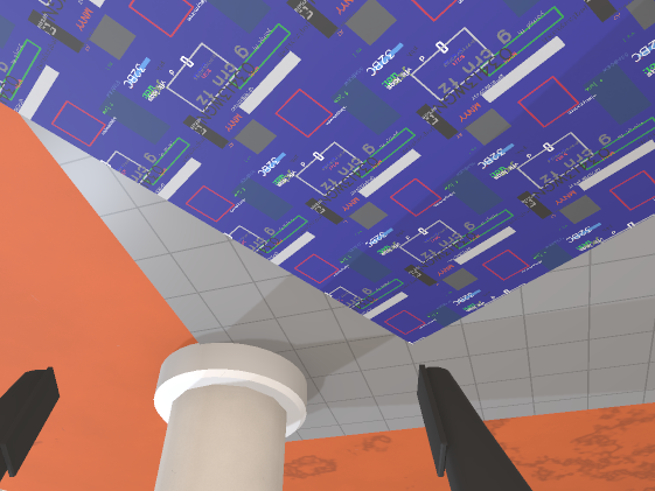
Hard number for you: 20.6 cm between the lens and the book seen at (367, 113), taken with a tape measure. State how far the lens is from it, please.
20.6 cm.

